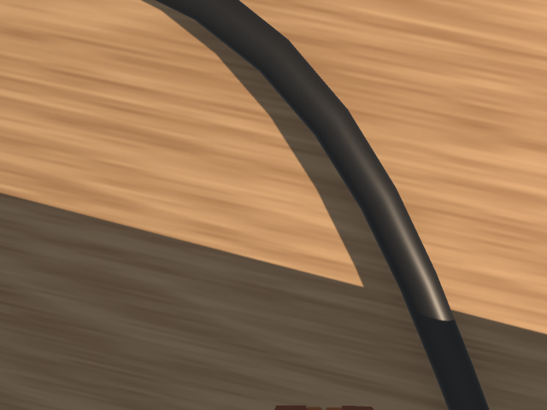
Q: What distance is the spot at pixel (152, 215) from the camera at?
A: The distance from the camera to the spot at pixel (152, 215) is 4.1 inches.
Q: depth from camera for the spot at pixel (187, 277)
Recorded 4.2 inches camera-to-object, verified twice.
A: The range from the camera to the spot at pixel (187, 277) is 4.2 inches.
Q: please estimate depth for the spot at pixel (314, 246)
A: The spot at pixel (314, 246) has a depth from the camera of 4.1 inches.
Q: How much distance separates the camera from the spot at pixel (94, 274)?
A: The spot at pixel (94, 274) sits 4.3 inches from the camera.
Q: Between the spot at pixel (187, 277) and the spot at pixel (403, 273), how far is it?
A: As the crow flies, the spot at pixel (403, 273) to the spot at pixel (187, 277) is 1.5 inches.
